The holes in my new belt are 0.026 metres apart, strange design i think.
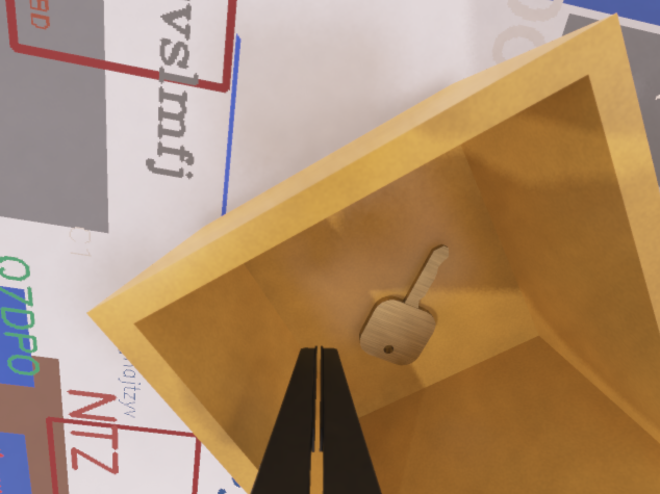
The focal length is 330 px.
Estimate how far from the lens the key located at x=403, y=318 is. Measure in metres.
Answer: 0.126 metres
